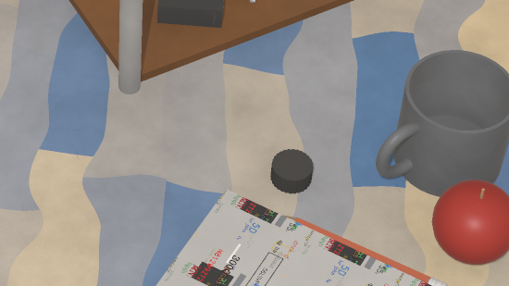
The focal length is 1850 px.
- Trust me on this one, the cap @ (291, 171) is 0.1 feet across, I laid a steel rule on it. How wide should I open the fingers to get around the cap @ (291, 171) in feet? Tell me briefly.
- 0.1 feet
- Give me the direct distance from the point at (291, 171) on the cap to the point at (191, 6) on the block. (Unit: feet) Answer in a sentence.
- It comes to 0.6 feet.
